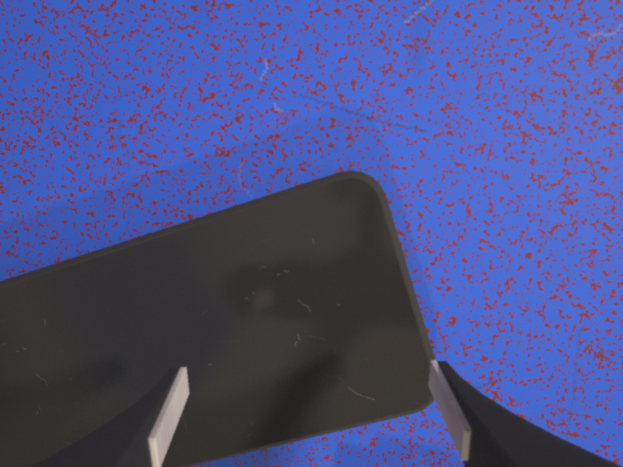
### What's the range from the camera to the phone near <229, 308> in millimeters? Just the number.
125

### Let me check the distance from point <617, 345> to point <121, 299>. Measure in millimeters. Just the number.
138

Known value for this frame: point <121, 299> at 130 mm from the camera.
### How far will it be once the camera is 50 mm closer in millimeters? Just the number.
80

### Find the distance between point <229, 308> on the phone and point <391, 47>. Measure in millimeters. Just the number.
85

